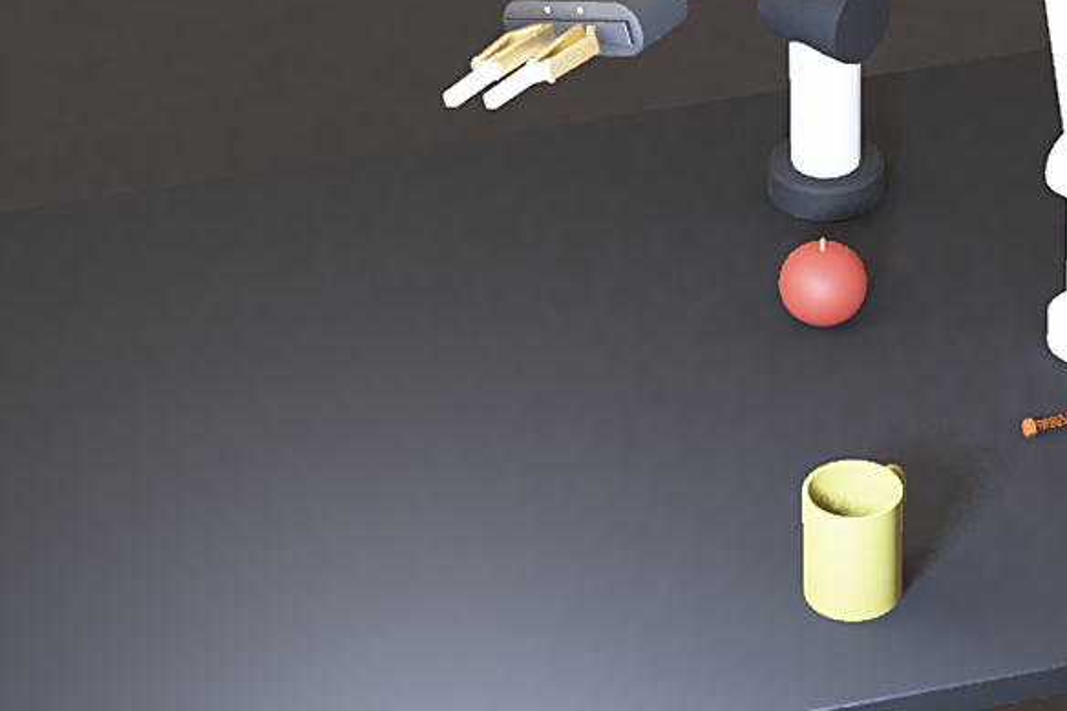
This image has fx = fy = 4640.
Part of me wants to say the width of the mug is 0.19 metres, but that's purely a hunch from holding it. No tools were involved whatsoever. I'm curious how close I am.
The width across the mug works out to 0.07 metres.
